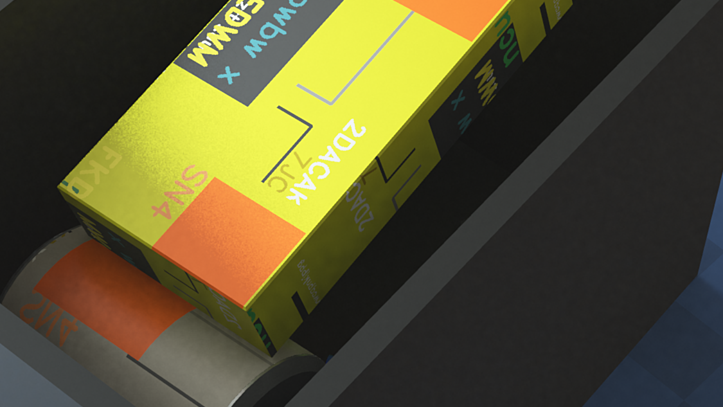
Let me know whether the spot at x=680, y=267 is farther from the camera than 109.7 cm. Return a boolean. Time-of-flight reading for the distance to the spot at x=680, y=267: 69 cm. False
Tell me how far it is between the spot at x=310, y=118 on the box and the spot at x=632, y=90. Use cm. 8.7 cm
